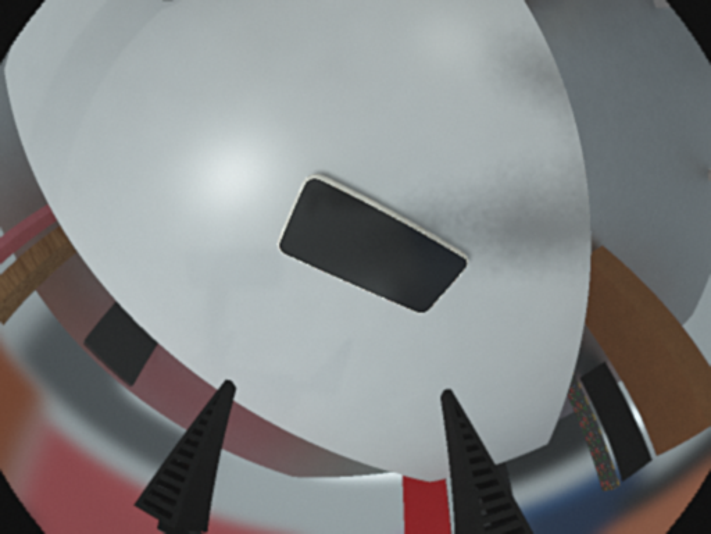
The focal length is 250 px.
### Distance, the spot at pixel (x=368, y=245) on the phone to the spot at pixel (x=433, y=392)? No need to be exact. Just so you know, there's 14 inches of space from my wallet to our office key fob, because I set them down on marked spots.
11 inches

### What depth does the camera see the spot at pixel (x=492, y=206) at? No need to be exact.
7 inches

